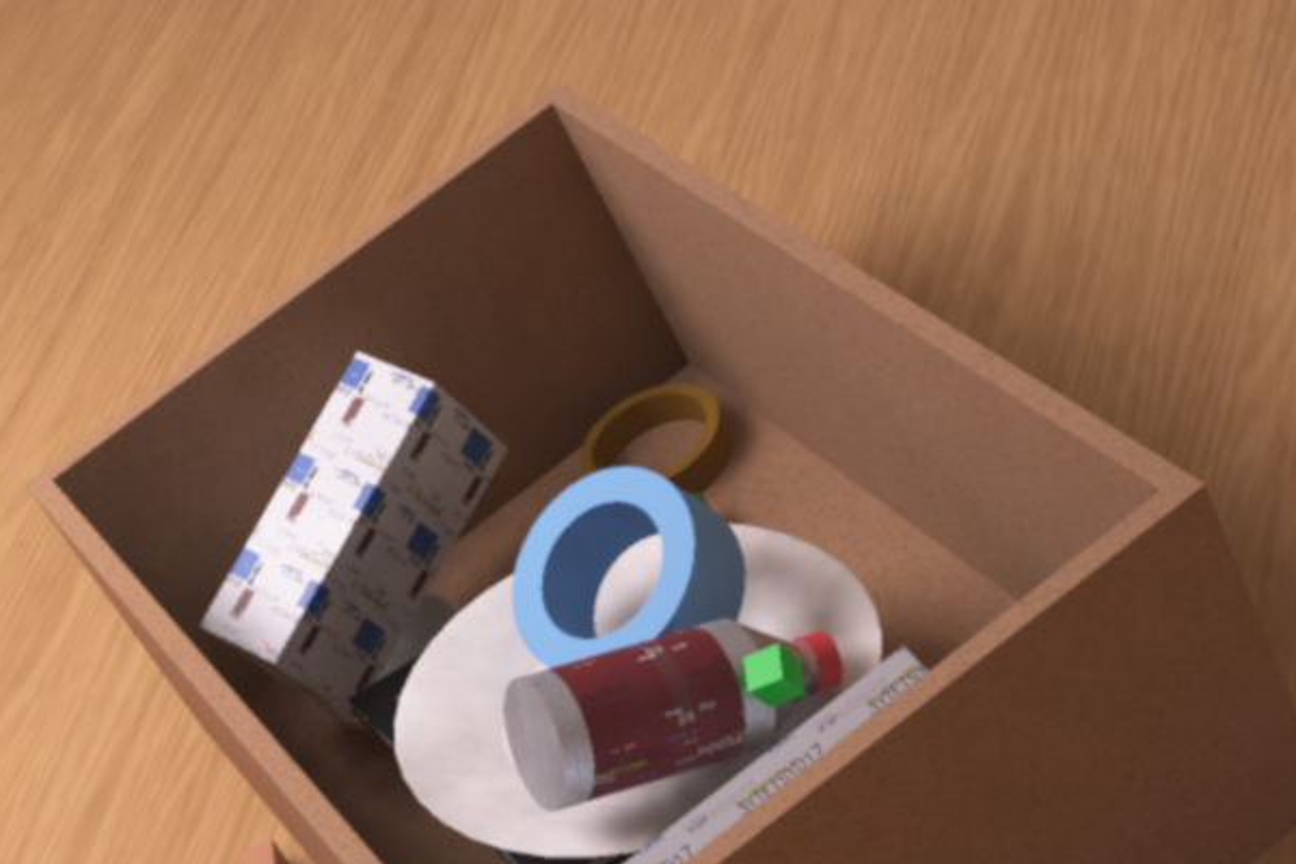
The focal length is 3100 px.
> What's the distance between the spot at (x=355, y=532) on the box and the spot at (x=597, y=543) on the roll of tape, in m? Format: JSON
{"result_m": 0.17}
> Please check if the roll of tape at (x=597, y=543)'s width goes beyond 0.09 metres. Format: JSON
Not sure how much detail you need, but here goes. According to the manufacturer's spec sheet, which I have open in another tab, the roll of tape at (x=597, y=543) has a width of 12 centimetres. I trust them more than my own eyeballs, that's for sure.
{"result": true}
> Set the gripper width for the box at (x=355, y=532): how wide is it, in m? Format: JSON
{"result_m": 0.11}
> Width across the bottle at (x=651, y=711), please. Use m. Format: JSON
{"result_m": 0.07}
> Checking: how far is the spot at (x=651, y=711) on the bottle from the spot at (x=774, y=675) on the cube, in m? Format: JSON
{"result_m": 0.06}
